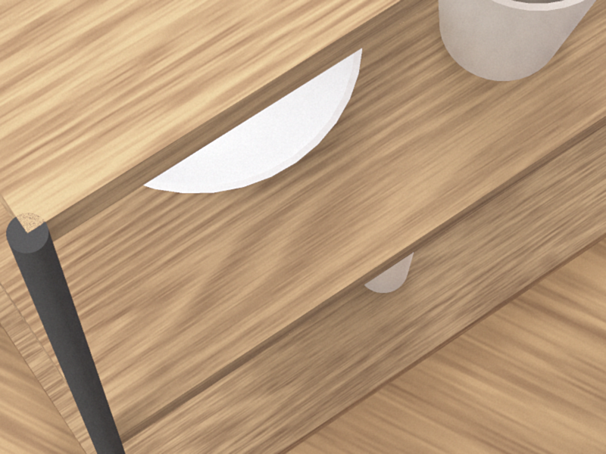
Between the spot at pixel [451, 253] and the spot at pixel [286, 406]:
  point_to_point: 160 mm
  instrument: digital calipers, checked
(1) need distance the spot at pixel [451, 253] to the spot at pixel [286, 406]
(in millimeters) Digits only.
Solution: 160
